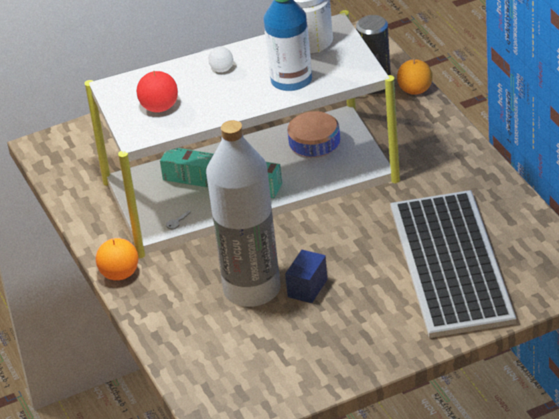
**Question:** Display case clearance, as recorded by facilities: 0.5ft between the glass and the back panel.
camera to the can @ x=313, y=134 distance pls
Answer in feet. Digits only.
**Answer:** 10.4

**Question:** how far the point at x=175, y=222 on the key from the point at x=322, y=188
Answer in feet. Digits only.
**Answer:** 0.8

